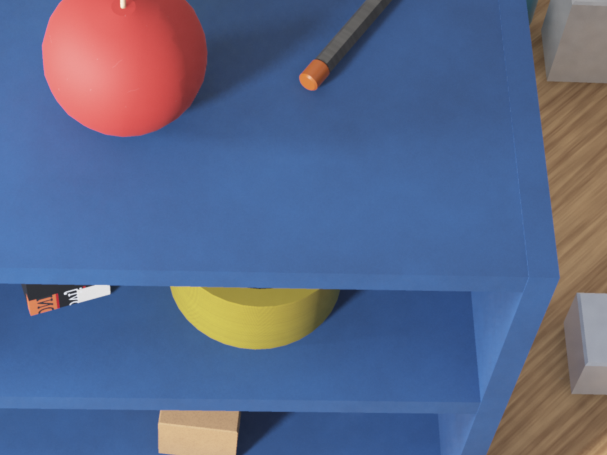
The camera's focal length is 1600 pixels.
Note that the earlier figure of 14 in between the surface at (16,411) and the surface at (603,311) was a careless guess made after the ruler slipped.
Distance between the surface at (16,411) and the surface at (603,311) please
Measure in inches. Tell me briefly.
roughly 17.4 in
